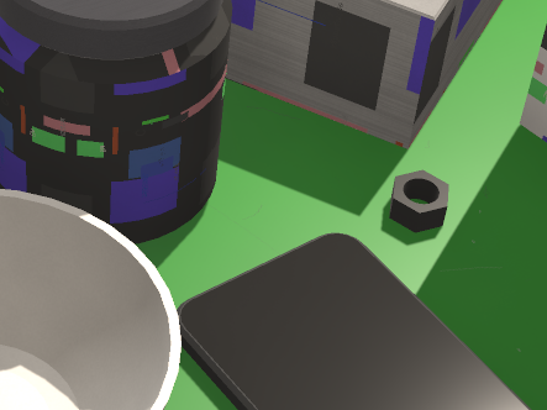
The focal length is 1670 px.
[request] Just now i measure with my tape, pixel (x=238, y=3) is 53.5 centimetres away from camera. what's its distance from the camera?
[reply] 53.5 centimetres
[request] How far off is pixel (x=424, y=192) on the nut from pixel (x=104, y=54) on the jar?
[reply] 12.7 centimetres
